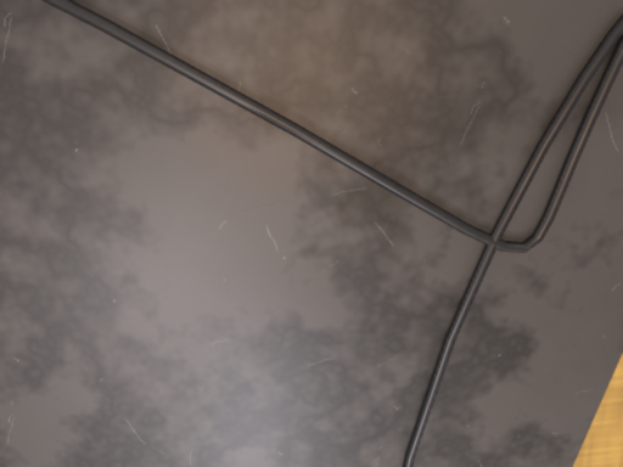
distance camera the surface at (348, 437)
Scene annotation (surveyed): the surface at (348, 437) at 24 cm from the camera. 24 cm
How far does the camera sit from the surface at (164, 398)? about 22.9 cm
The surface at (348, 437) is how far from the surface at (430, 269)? about 8.9 cm
